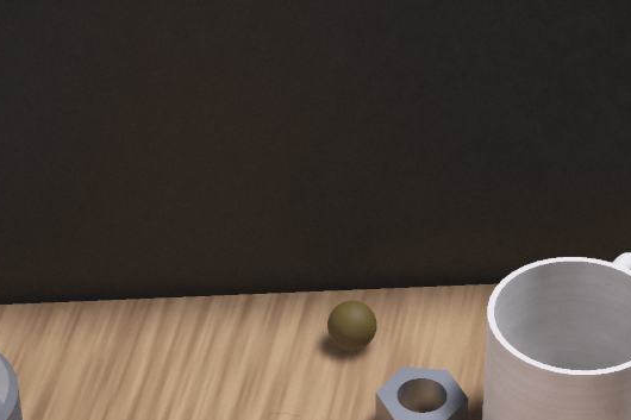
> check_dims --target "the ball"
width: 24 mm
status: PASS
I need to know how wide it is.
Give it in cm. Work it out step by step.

Actual span = 2.4 cm (your figure)
There's nothing to calculate: the width is 2.4 cm.
